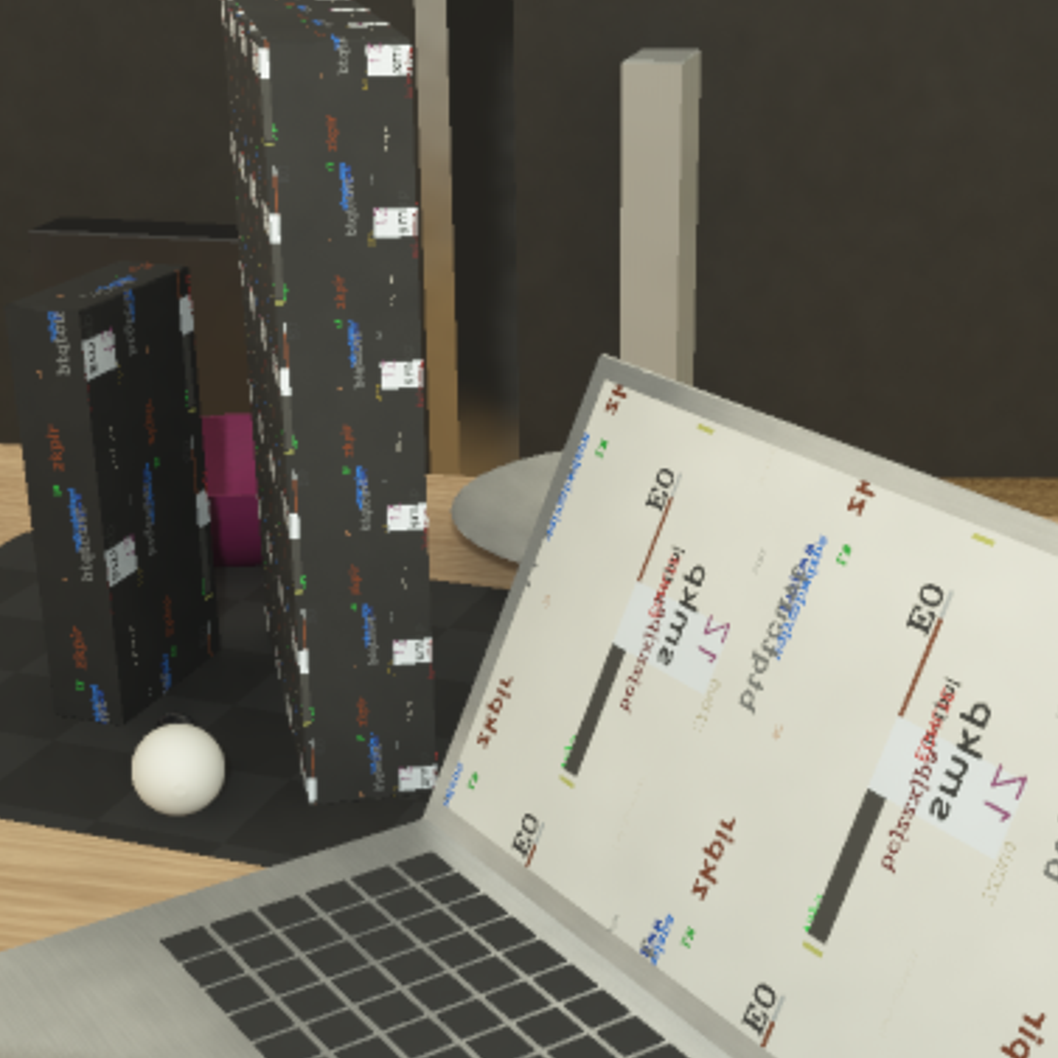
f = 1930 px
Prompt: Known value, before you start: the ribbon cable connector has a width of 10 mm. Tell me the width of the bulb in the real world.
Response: 37 mm.

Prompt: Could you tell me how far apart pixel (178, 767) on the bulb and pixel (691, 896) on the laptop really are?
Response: 237 mm.

